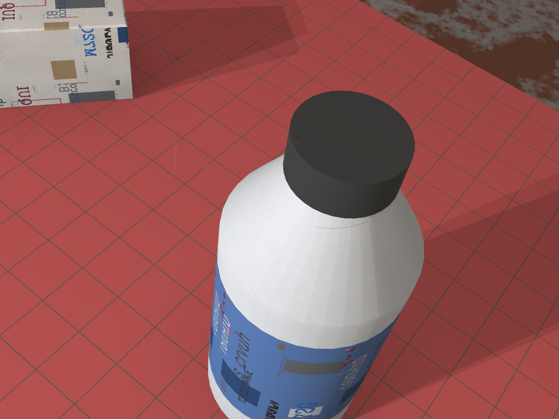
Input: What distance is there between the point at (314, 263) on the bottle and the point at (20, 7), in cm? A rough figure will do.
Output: 21 cm or so.
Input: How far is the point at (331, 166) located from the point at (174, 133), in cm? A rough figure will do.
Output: Close to 19 cm.
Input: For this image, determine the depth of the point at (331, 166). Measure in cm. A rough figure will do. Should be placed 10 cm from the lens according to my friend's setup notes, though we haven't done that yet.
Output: The camera is 15 cm from the point at (331, 166).
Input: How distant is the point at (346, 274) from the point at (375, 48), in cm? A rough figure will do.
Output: About 25 cm, straight-line.
